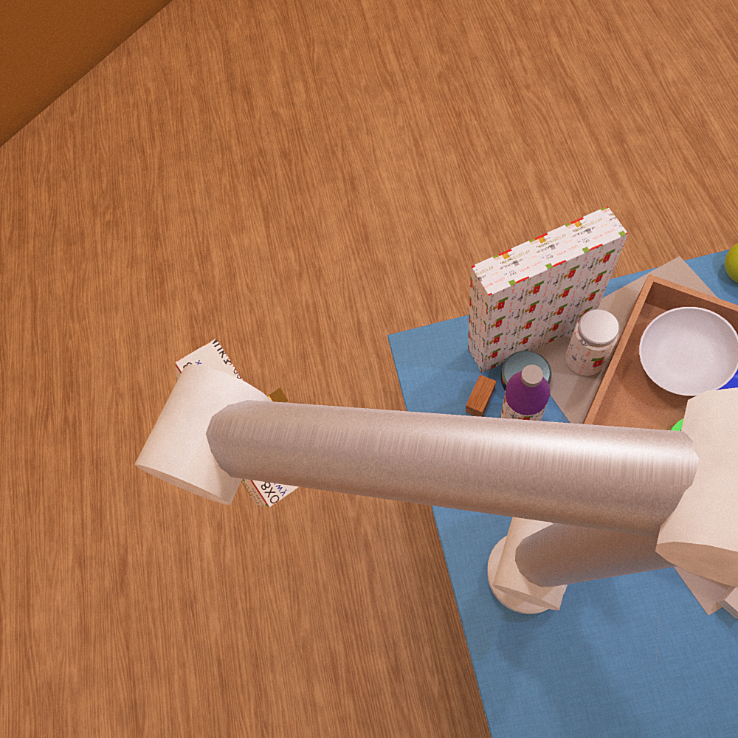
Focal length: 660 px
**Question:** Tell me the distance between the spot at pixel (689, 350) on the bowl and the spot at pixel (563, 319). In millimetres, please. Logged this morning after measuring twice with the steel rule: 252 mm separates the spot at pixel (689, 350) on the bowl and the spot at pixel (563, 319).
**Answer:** 252 mm.

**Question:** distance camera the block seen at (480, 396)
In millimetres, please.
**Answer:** 1341 mm.

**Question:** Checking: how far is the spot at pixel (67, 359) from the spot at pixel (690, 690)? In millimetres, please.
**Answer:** 2236 mm.

